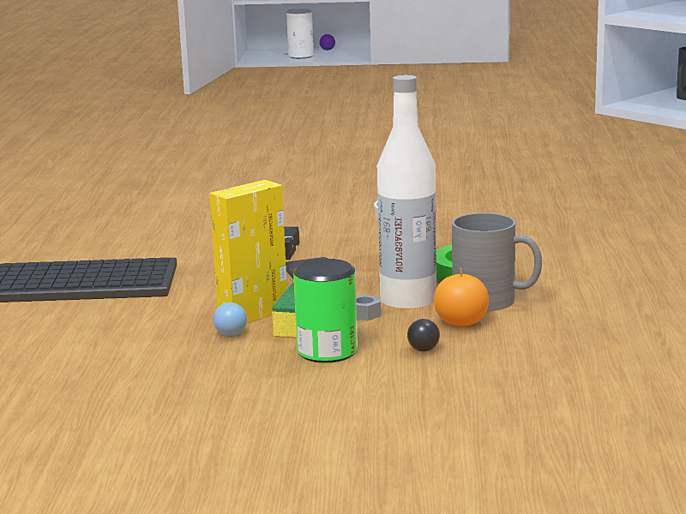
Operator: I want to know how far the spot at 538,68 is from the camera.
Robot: Close to 3.3 m.
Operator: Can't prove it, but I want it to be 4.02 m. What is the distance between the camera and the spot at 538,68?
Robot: Looks like 3.3 m.
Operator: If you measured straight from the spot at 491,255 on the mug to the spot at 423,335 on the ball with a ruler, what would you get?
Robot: Roughly 0.18 m in a straight line.
